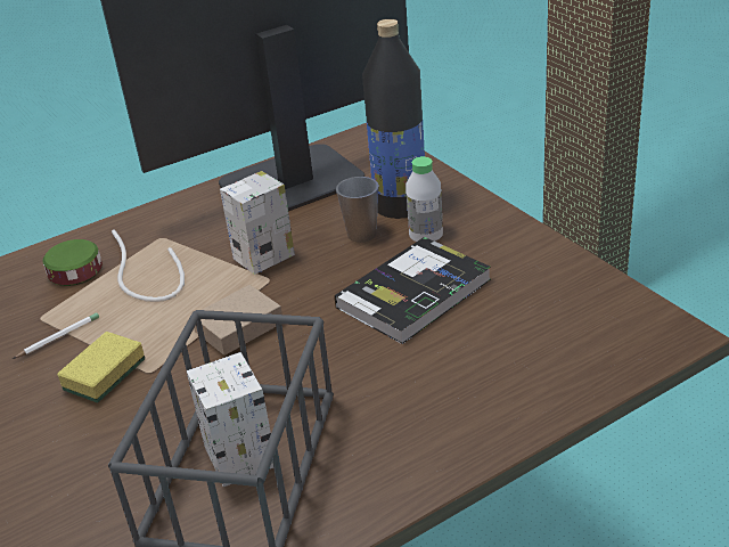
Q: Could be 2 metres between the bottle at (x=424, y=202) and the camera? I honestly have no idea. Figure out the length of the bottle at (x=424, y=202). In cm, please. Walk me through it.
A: Distance from the camera: about 149.6 cm
Edge pixels: (421, 157), (426, 237)
Span in pixels = sqrt((426 - 421)^2 + (237 - 157)^2) = 80 px
Focal length: about 990 px
True span = distance from the camera * span in pixels / focal length = 149.6 * 80 / 990 = 12.1 cm
